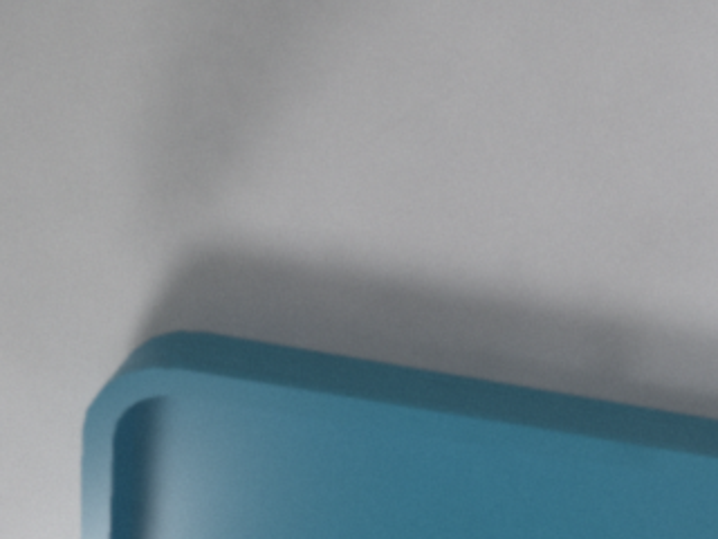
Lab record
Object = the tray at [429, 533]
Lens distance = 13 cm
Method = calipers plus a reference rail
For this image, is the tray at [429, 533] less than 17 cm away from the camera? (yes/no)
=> Yes
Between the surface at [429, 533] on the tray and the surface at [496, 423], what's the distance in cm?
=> 4 cm
